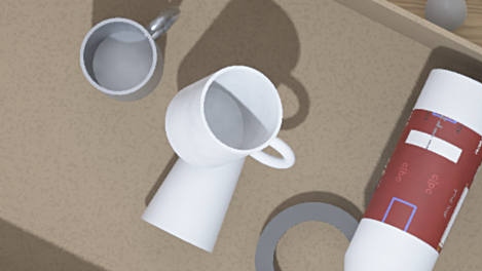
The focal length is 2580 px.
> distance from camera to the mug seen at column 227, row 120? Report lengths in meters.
2.37 m
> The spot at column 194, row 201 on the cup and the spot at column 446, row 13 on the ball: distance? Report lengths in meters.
0.29 m
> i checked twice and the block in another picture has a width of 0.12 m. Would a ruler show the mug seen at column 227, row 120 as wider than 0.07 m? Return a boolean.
True
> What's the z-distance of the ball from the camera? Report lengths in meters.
2.4 m
